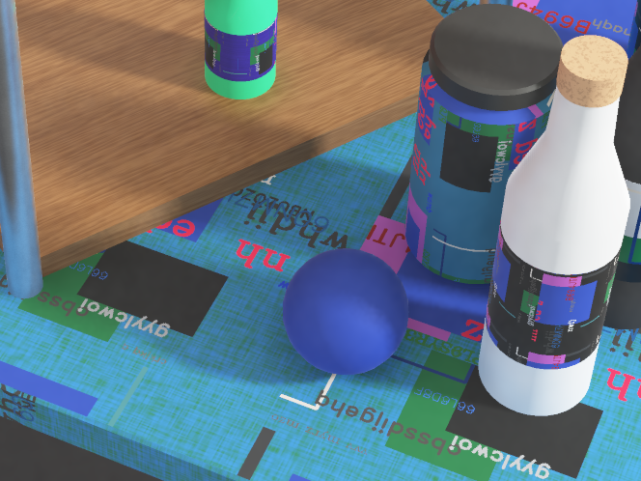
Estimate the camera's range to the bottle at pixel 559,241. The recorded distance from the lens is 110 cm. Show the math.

Distance from the camera ≈ 110.0 cm (as stated)
No estimate is needed, so the answer is 110.0 cm.
